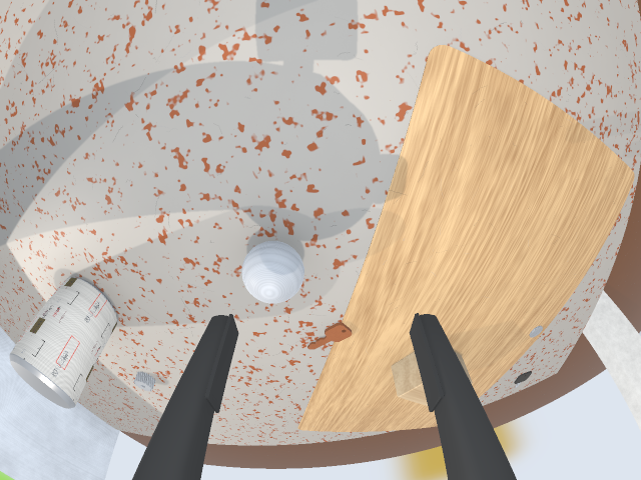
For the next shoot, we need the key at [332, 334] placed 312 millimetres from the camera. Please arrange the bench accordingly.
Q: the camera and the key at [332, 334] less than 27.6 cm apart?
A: Yes
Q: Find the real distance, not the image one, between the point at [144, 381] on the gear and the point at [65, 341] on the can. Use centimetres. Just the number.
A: 16
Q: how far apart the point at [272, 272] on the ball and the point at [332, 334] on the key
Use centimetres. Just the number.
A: 10.7
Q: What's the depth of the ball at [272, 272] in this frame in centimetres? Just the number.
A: 15.8
